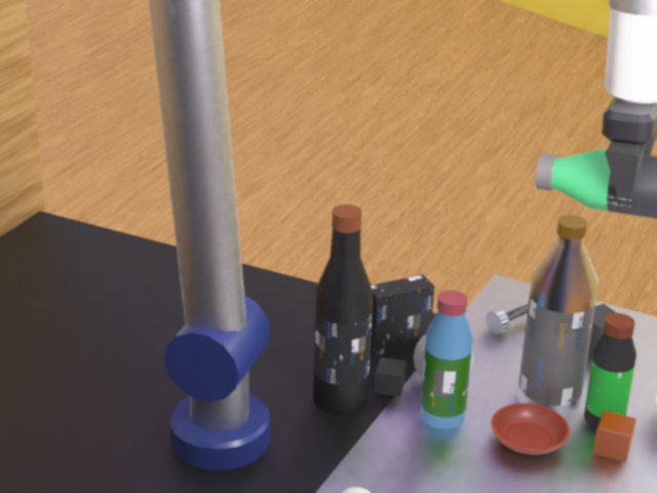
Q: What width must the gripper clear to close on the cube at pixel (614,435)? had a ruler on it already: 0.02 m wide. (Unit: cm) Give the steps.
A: Physical span: about 2.0 cm (from the question)
So the width is 2.0 cm.
